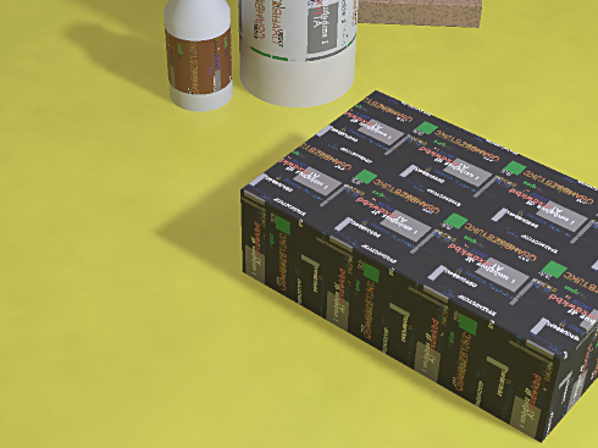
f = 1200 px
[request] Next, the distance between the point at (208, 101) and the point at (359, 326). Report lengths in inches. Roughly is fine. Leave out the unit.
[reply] 10
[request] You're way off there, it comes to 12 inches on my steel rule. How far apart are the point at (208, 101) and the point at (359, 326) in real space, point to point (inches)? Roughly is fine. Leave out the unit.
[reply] 12
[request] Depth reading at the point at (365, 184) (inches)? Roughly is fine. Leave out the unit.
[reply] 34
